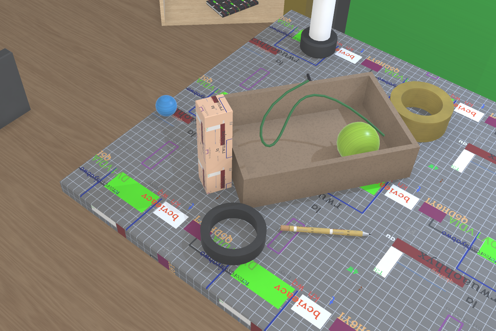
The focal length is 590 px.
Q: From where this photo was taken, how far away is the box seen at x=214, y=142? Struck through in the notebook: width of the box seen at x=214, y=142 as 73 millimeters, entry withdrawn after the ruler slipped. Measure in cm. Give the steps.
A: Real span ≈ 5.6 cm
Endpoints: (197, 144), (231, 143)
Span in pixels = √((231 - 197)² + (144 - 143)²) = 34 px
Distance = focal length · real span / span in pixels = 590 · 5.6 / 34 = 97.2 cm
